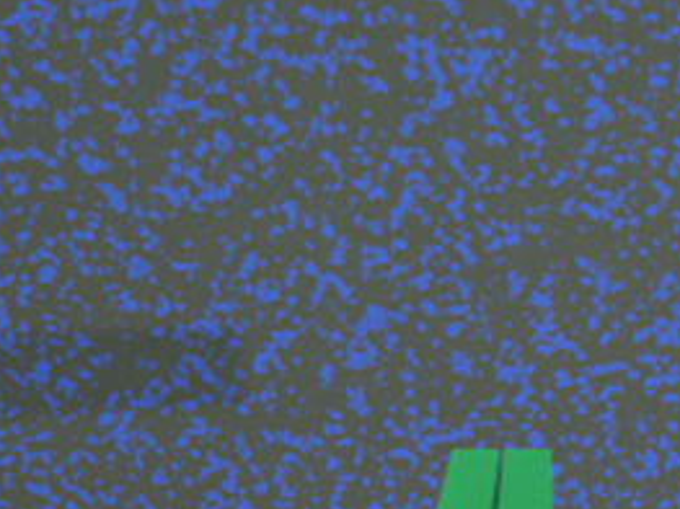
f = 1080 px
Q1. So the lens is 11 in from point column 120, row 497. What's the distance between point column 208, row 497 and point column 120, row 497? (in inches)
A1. 0.8

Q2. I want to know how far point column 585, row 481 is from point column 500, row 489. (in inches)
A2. 3.5

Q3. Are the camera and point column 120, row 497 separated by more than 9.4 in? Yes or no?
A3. Yes.

